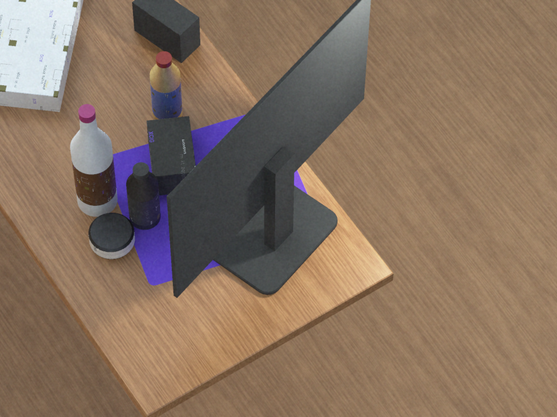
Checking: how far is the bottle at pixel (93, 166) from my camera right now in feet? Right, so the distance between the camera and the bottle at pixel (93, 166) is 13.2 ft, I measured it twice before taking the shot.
13.2
